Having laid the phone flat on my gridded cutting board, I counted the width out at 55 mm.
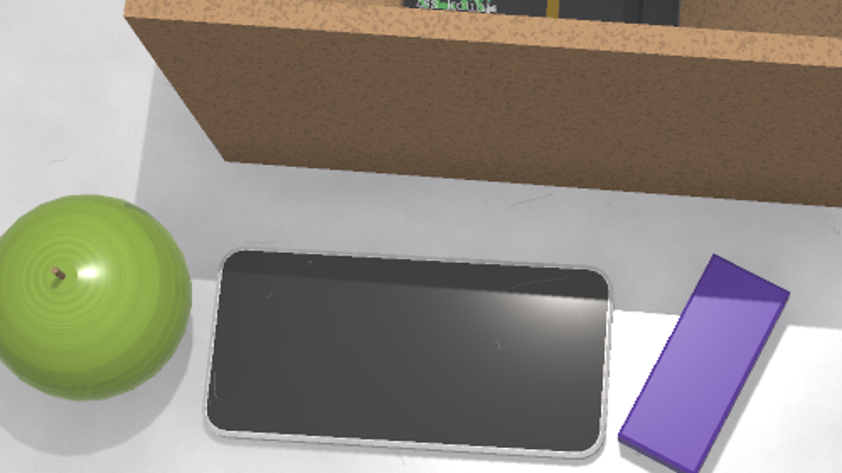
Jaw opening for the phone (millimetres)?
55 mm
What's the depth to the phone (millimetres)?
607 mm
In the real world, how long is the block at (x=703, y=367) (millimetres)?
59 mm
